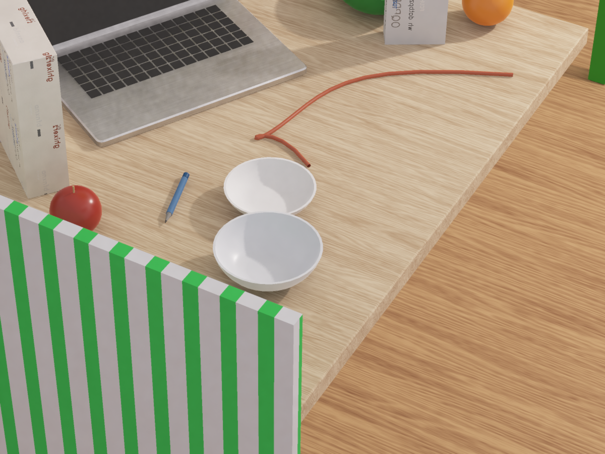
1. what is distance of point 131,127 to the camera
2.4 m
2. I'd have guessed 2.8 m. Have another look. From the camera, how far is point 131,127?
2.4 m
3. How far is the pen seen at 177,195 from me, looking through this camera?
2.3 m
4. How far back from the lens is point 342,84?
2.5 m
